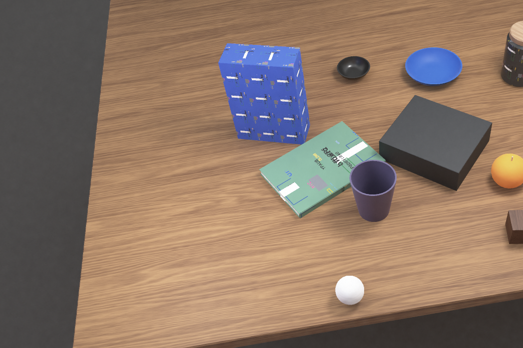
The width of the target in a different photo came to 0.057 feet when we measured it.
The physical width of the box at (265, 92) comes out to 0.5 feet.
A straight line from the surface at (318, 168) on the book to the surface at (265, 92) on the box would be 0.6 feet long.
